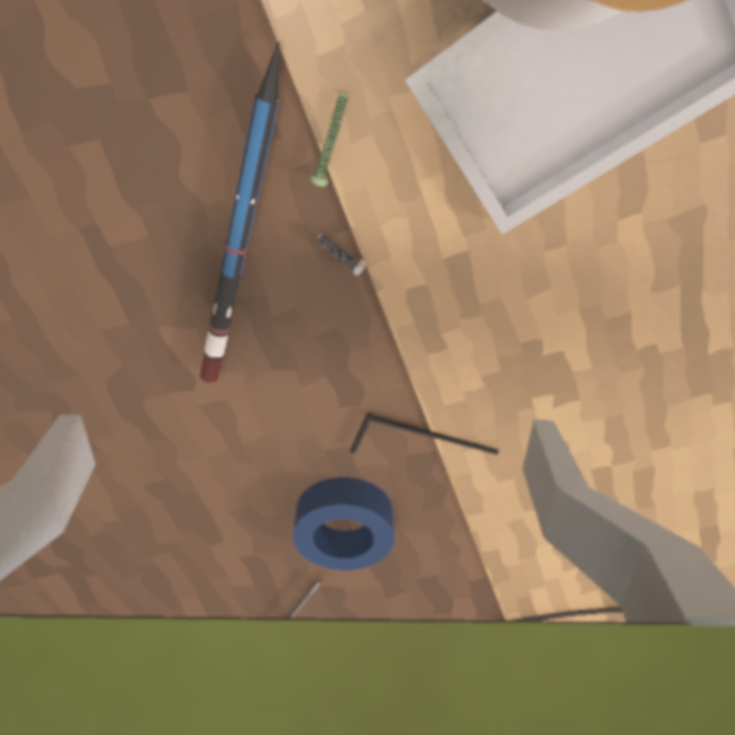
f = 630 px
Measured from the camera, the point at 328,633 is 3.6 in away.
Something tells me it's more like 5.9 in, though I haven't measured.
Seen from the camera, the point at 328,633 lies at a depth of 3.6 in.
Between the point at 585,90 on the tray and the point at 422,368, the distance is 5 in.
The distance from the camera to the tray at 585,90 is 8.4 in.
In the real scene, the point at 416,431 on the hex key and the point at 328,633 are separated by 8.4 in, point to point.
